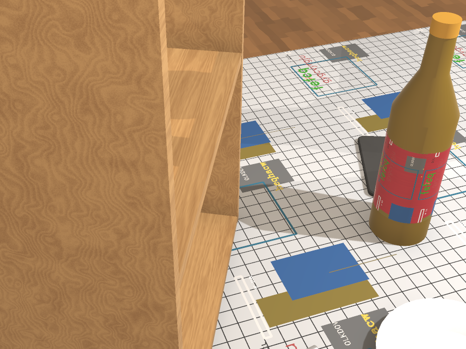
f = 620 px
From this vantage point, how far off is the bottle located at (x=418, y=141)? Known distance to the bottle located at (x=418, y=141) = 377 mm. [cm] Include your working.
Depth = 37.7 cm (your figure)
Answer: 37.7 cm
